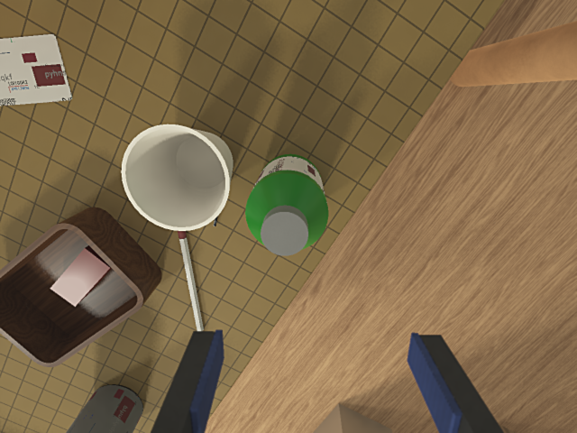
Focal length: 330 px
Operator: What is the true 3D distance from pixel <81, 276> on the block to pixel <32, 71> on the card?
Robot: 19.6 centimetres
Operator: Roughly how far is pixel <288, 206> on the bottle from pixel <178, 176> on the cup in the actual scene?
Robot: 14.9 centimetres
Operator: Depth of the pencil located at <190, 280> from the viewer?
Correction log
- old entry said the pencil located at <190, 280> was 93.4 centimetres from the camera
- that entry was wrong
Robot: 35.8 centimetres
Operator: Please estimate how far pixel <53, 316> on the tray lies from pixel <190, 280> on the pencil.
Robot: 17.4 centimetres
